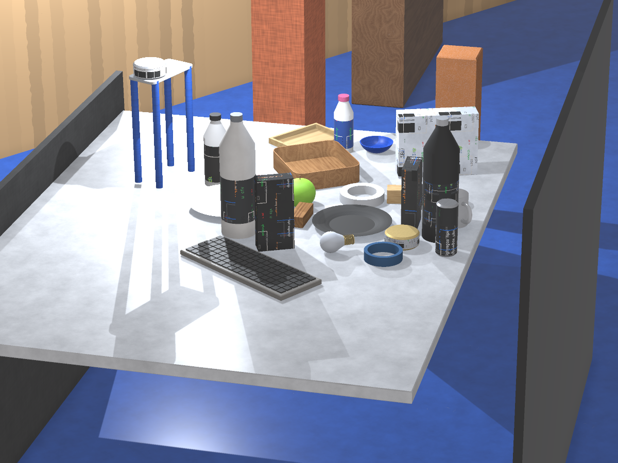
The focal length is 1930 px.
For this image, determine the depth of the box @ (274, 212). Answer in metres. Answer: Roughly 4.65 metres.
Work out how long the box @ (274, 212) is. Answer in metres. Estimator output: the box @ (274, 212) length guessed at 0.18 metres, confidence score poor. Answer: Roughly 0.19 metres.
